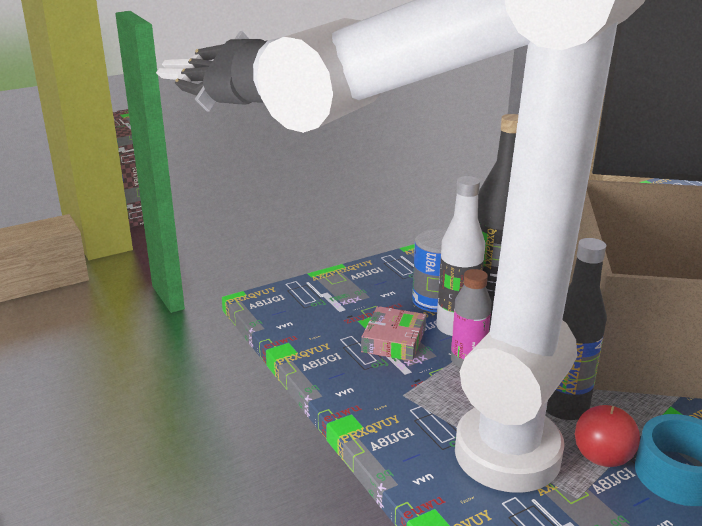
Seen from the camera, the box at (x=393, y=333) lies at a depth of 110.9 centimeters.
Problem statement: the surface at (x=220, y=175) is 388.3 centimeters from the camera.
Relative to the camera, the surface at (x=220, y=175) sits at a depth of 388.3 centimeters.
